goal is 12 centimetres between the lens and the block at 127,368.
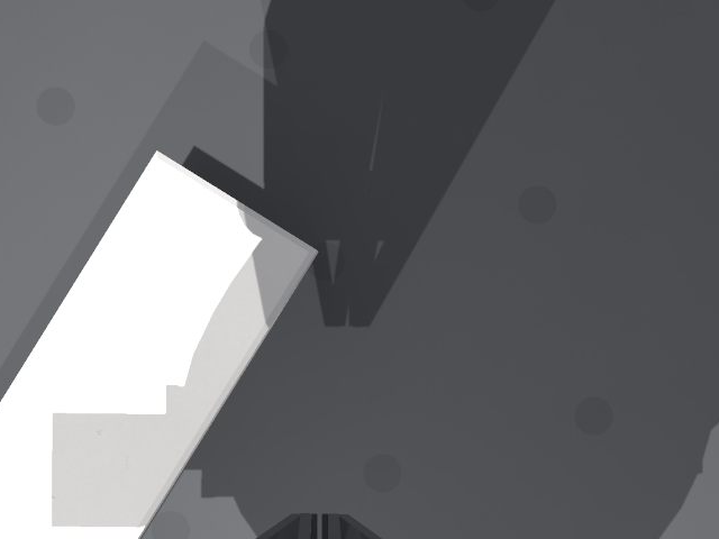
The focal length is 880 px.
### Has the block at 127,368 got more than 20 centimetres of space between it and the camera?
nope

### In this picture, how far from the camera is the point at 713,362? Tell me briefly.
Somewhere near 20.4 centimetres.

